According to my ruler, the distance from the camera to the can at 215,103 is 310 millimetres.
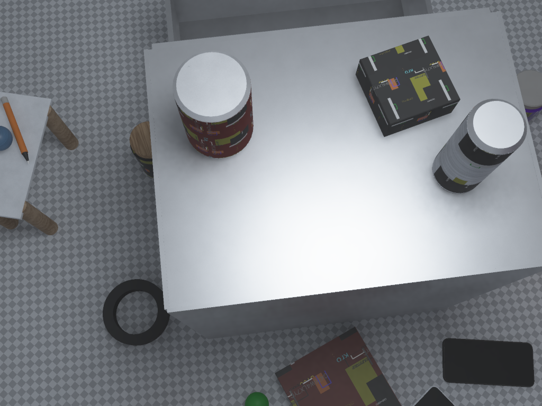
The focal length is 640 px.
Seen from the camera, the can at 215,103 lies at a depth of 310 millimetres.
